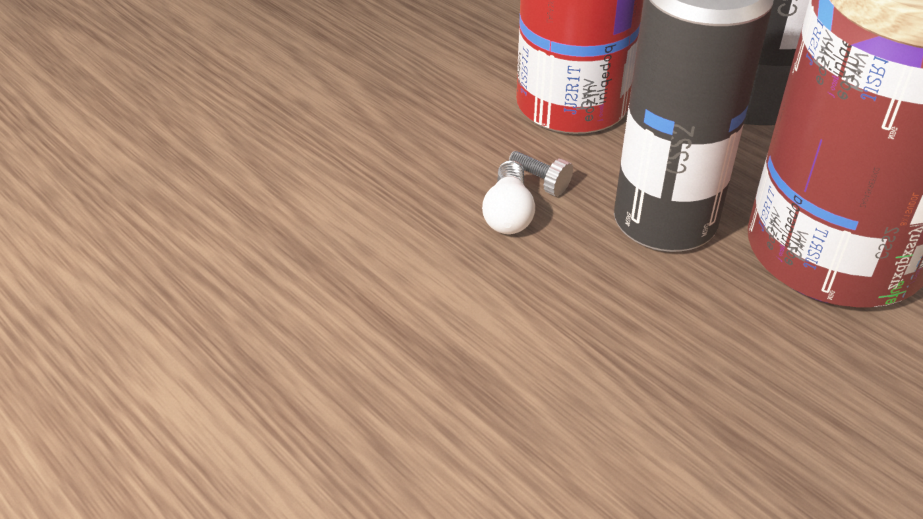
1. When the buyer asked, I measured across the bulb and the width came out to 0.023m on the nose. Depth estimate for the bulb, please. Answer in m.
Depth: 0.455m.
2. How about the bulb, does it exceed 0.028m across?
no
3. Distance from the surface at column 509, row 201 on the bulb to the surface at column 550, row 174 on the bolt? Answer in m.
I get 0.038m.
